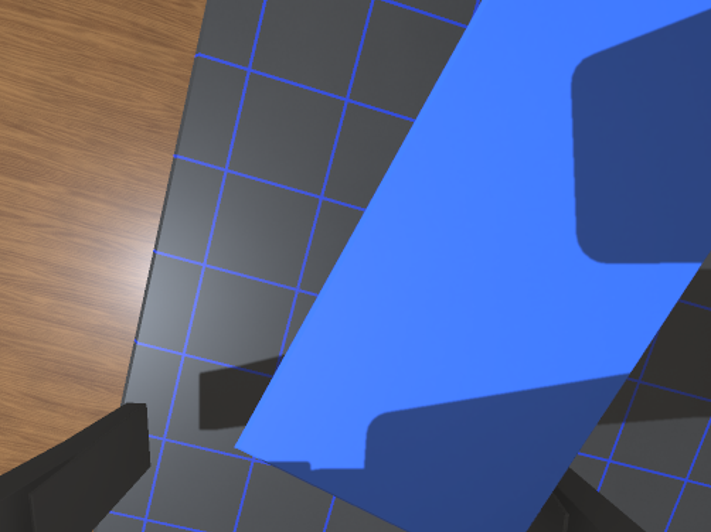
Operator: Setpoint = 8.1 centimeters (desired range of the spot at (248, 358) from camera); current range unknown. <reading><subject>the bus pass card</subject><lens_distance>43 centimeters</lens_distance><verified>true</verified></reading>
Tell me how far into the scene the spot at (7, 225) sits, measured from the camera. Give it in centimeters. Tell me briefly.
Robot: Roughly 70.3 centimeters from the viewpoint.
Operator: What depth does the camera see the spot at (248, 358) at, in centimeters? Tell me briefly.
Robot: Looks like 11.3 centimeters.
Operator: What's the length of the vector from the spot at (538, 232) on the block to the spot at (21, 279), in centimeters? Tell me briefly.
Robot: I get 91.9 centimeters.
